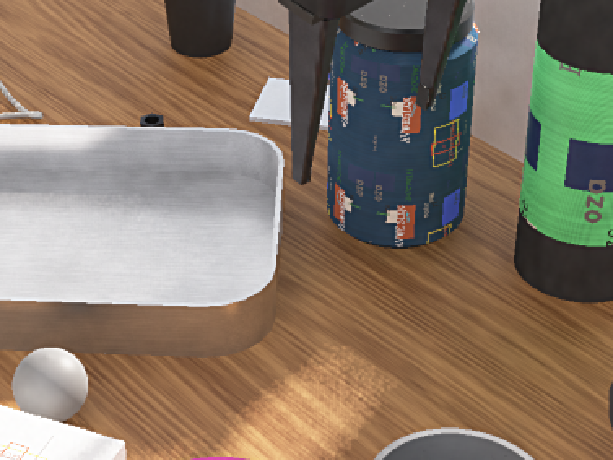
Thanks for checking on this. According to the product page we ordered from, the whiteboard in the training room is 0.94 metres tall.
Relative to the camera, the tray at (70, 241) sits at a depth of 0.953 metres.
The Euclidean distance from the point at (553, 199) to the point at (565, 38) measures 0.1 metres.
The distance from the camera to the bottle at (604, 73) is 0.83 metres.
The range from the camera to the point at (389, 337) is 0.886 metres.
